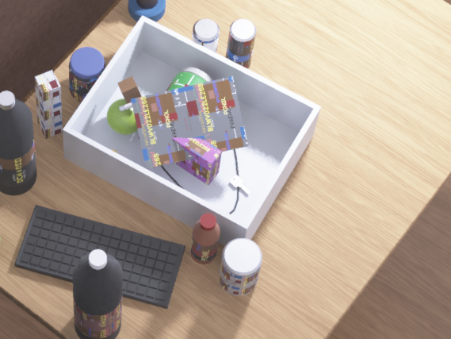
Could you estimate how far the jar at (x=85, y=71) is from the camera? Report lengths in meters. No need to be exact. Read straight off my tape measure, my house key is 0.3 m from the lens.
Maybe 3 m.

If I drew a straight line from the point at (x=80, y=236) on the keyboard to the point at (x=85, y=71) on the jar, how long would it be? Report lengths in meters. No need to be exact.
approx 0.3 m

